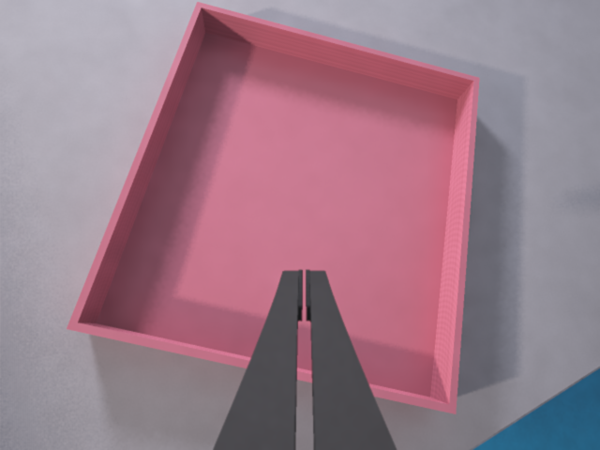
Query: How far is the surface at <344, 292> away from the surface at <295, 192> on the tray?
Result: around 2.7 inches
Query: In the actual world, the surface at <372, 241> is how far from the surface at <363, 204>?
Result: around 1 inch
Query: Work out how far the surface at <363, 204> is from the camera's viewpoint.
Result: around 9.1 inches
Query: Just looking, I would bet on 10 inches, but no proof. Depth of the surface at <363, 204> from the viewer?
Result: around 9.1 inches
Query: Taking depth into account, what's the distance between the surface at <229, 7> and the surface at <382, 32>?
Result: around 4.7 inches
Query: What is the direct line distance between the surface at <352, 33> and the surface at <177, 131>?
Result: around 6.1 inches
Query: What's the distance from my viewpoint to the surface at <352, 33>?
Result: around 10.8 inches
